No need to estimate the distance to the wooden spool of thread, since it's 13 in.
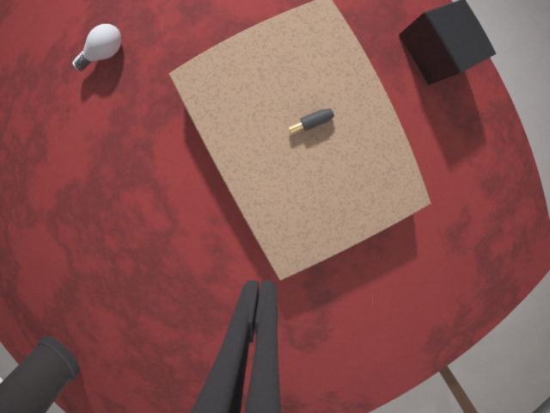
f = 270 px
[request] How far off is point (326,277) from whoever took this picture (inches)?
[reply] Roughly 10 in
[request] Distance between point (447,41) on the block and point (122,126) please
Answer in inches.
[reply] Roughly 12 in
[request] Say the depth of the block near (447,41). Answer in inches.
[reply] Roughly 6 in
